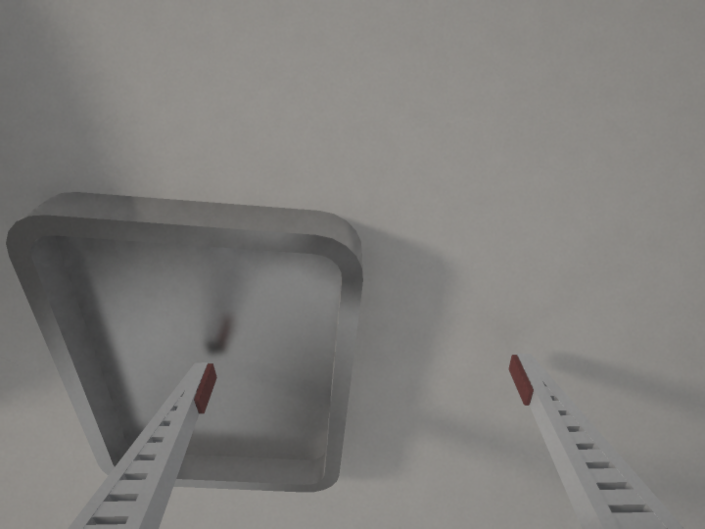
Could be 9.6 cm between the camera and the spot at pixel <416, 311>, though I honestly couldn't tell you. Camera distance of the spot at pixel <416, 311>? ~13.1 cm
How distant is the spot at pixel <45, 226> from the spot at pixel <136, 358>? ~5.5 cm
